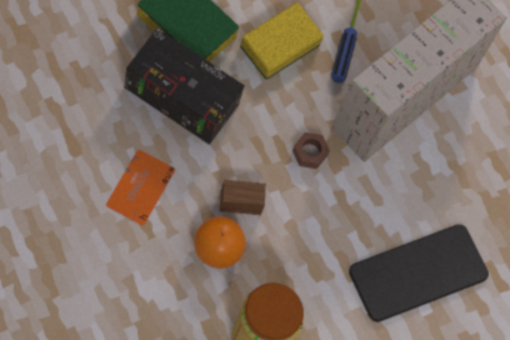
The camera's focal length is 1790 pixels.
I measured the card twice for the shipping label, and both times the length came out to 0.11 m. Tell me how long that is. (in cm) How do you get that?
Physical span = 11.0 cm (given)
There's nothing to calculate: the length is 11.0 cm.
